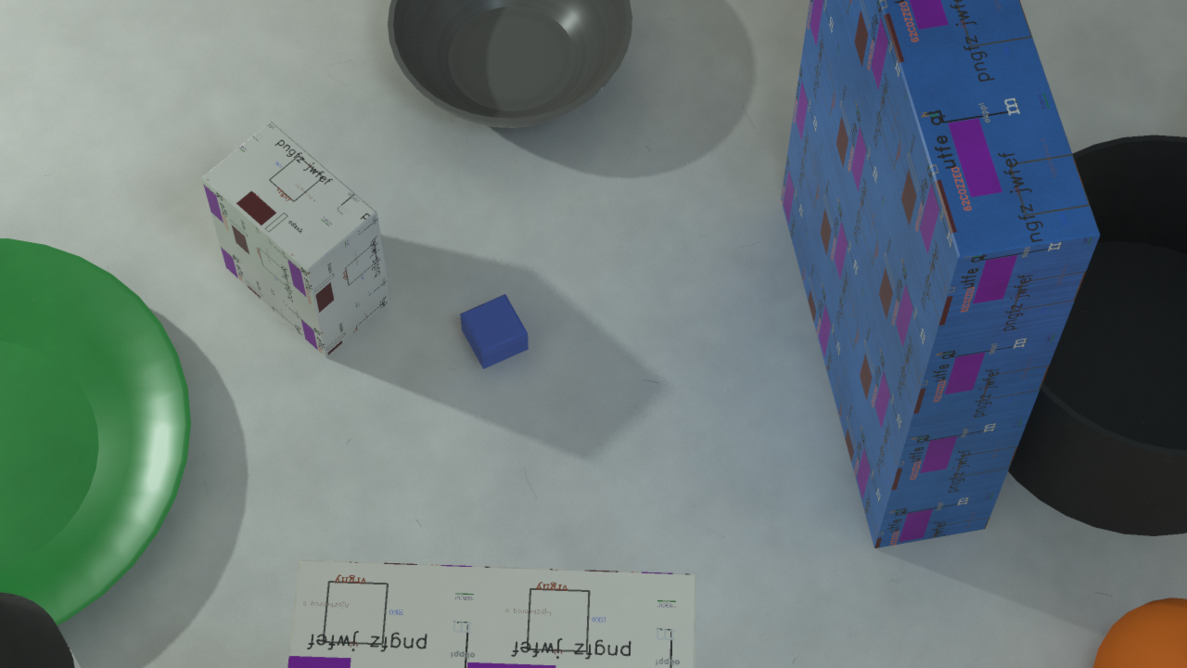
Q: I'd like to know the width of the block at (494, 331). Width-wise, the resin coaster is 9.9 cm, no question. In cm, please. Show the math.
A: Depth ~ 113.6 cm
Edges: (468, 343), (519, 320)
Span in pixels = sqrt((519 - 468)**2 + (343 - 320)**2) = 56 px
Focal length ~ 2300 px
Physical span = depth * span in pixels / focal length = 113.6 * 56 / 2300 = 2.8 cm
